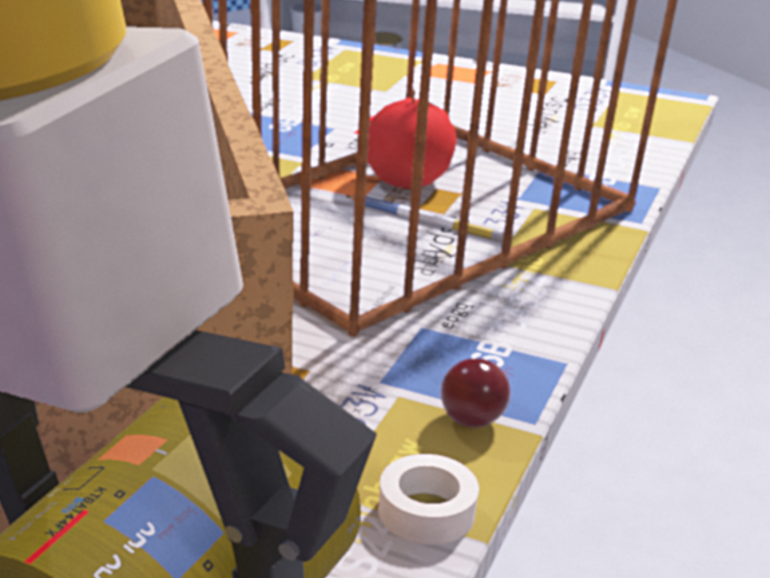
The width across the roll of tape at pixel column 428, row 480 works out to 0.048m.
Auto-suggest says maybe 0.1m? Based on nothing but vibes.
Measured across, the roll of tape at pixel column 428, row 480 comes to 0.048m.
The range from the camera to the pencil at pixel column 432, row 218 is 0.844m.
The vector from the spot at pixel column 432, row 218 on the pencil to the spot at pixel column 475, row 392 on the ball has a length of 0.27m.
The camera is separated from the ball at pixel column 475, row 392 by 0.615m.
